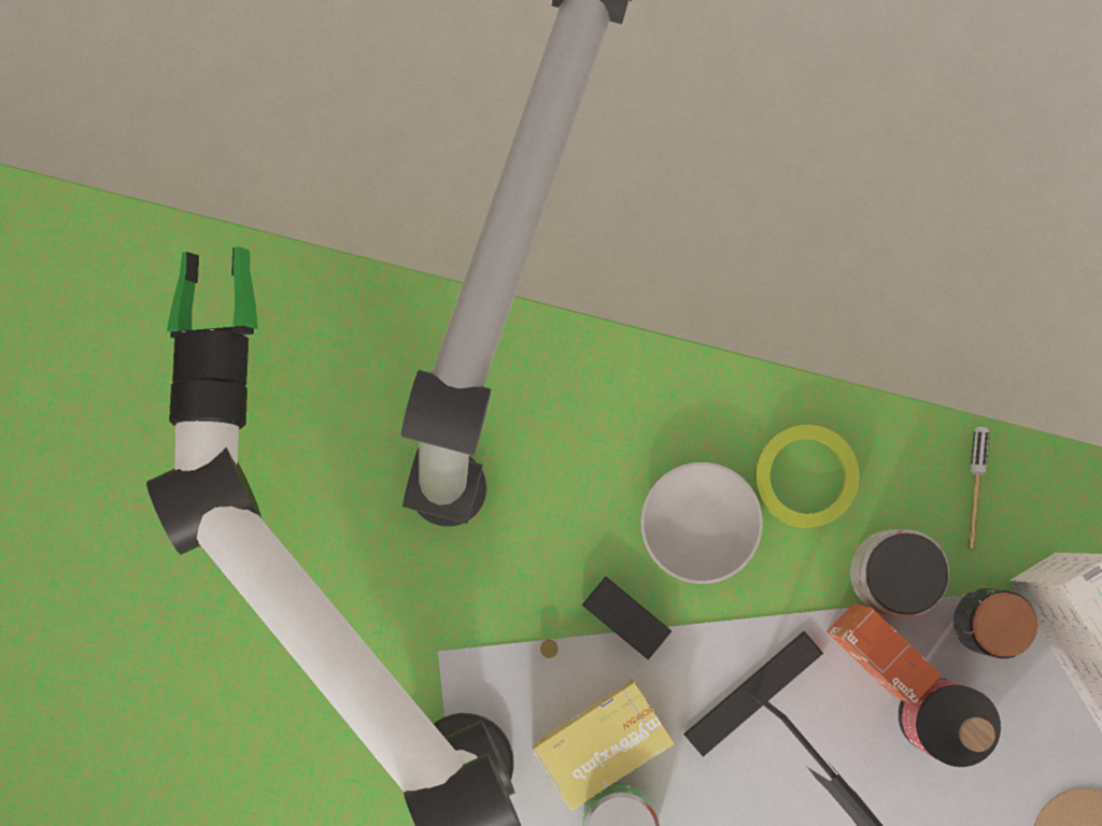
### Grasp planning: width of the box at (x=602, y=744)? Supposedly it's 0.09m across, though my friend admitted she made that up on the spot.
approximately 0.07m

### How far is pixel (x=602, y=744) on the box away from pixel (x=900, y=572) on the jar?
approximately 0.34m

